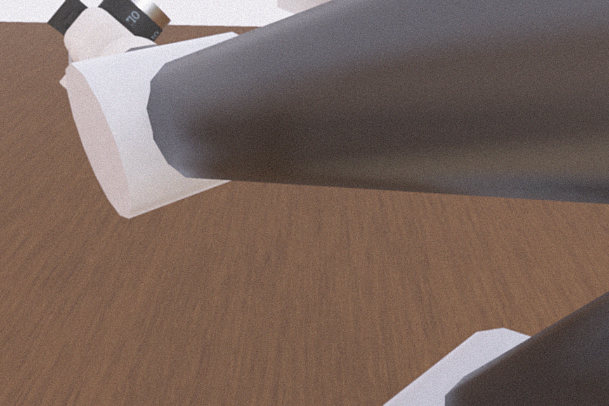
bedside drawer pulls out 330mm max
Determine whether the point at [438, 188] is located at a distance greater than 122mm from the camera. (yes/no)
yes

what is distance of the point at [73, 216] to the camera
1896mm or so.

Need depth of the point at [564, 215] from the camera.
Its depth is about 1938mm.

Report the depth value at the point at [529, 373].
It's roughly 185mm from the lens.

